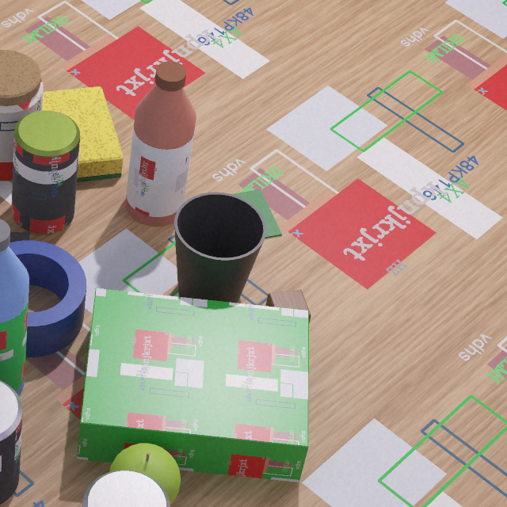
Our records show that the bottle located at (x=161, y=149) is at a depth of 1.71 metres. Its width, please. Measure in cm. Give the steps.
Depth = 171.0 cm, as given
Opposite edges: (132, 140), (191, 147)
Size in pixels = sqrt((191 - 132)^2 + (147 - 140)^2) = 59 px
Focal length: about 1690 px
Actual size = depth * size in pixels / focal length = 171.0 * 59 / 1690 = 6.0 cm
